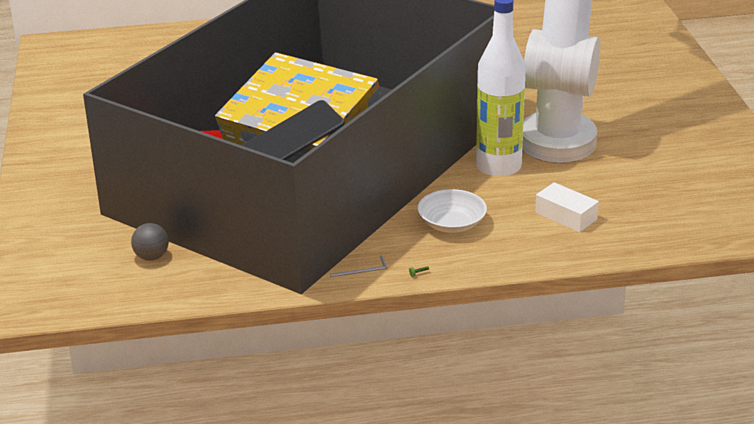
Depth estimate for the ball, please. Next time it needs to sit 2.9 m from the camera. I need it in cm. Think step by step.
True span ≈ 5.6 cm
Edges: (136, 254), (163, 228)
Apparent span = sqrt((163 - 136)^2 + (254 - 228)^2) = 37 px
Focal length ≈ 1390 px
Distance from the camera = focal length * true span / apparent span = 1390 * 5.6 / 37 = 210.4 cm
